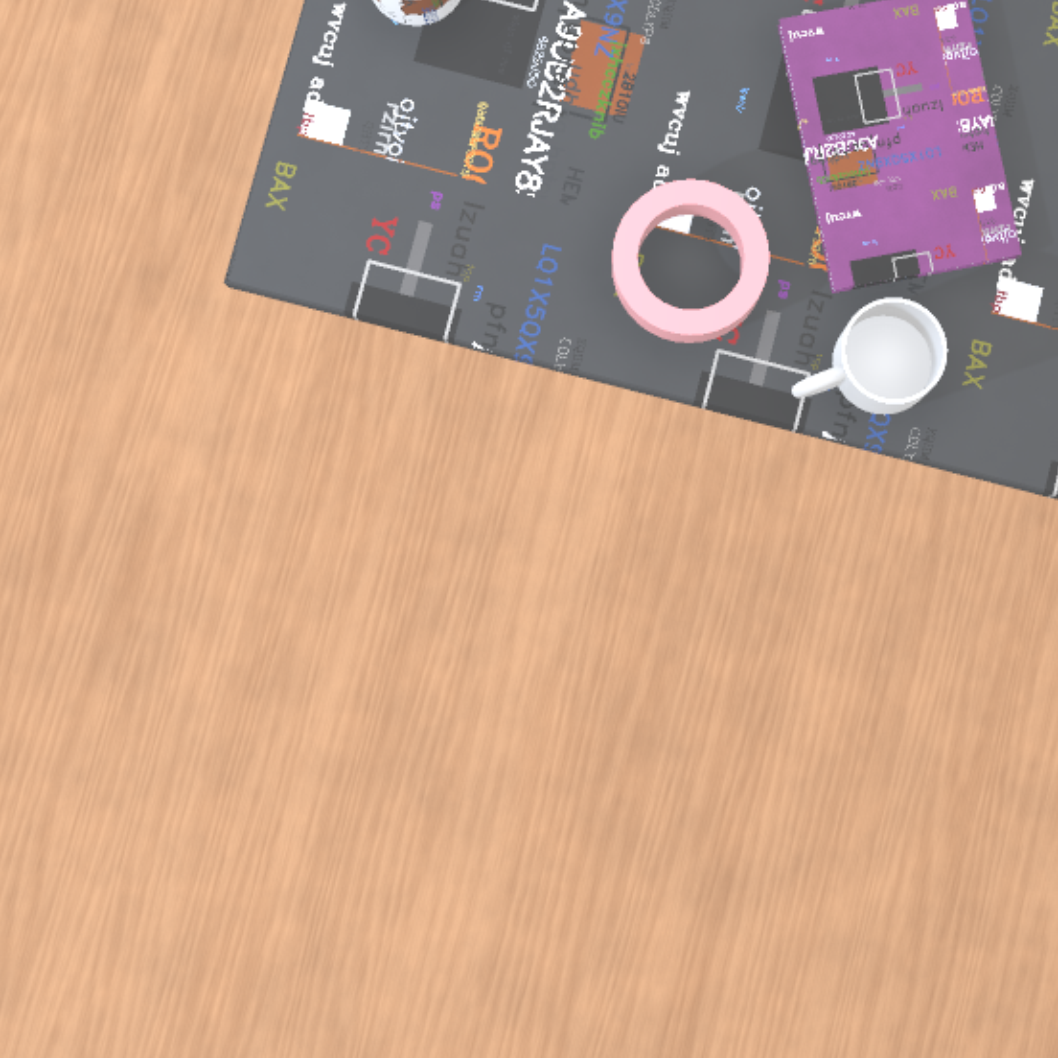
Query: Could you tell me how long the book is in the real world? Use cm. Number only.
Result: 20
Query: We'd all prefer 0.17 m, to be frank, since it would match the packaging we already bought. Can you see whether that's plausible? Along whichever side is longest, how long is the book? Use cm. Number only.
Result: 20
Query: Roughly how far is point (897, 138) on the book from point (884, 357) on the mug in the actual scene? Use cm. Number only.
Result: 16
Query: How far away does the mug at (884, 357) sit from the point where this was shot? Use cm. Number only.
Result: 215
